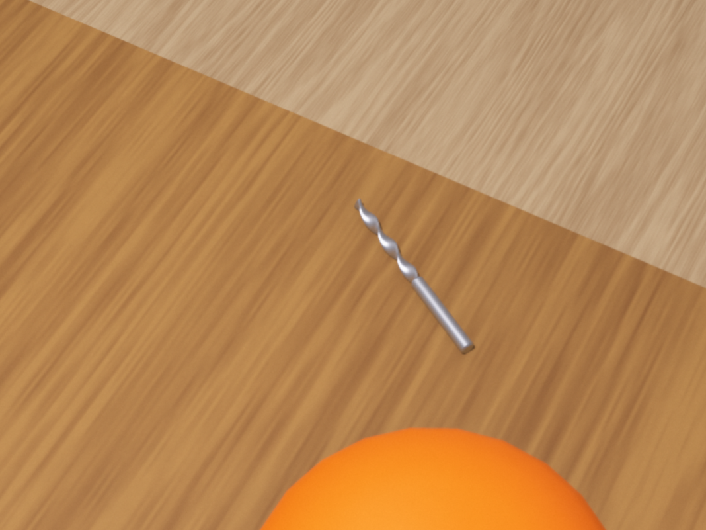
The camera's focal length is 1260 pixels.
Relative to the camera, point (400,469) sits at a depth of 22.8 centimeters.
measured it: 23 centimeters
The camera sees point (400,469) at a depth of 23 centimeters.
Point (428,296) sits 32.4 centimeters from the camera.
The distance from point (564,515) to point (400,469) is 3.1 centimeters.
